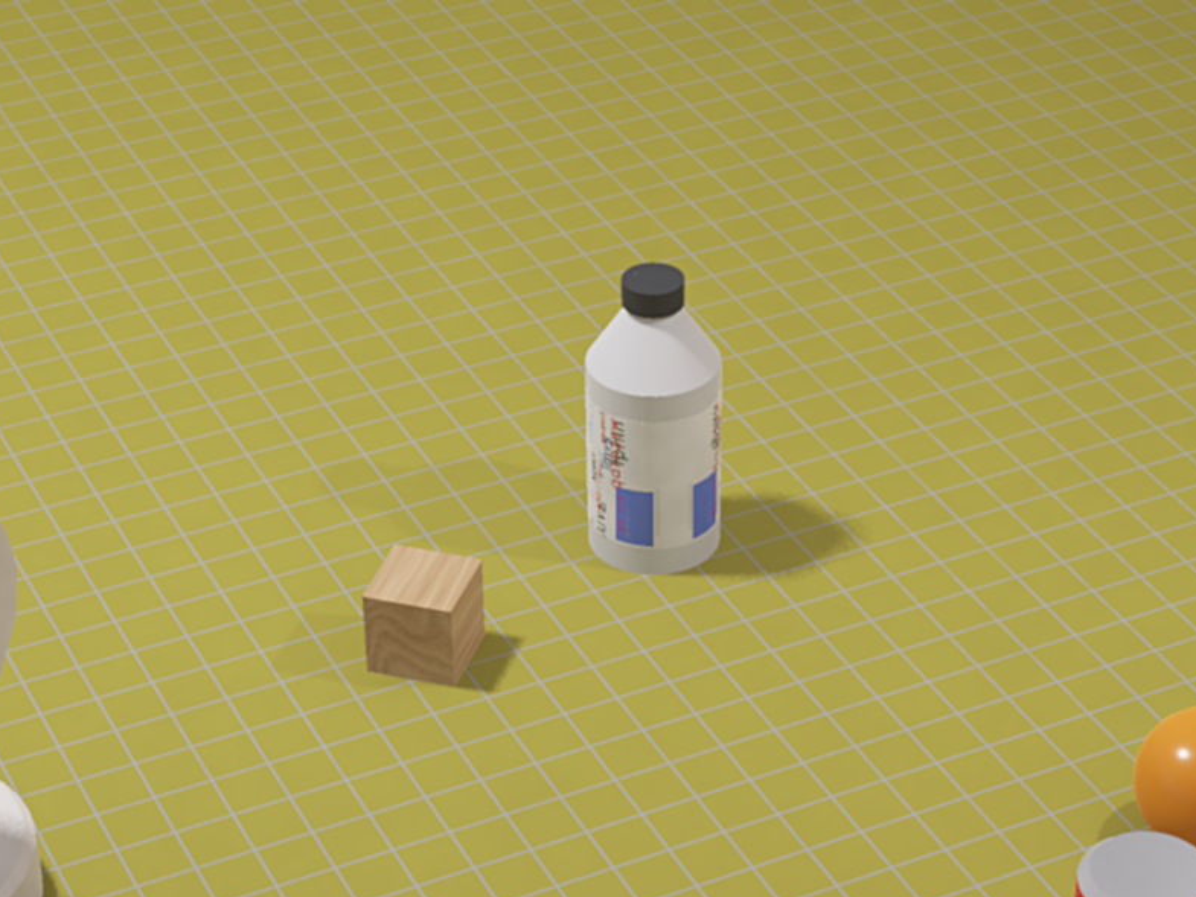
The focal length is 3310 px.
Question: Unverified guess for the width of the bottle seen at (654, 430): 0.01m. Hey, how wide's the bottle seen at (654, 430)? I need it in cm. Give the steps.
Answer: Distance from the camera ≈ 157.0 cm
Opposite edges: (587, 418), (719, 418)
Size in pixels = 719 - 587 = 132 px
Physical size = distance from the camera × size in pixels / focal length = 157.0 × 132 / 3310 = 6.3 cm
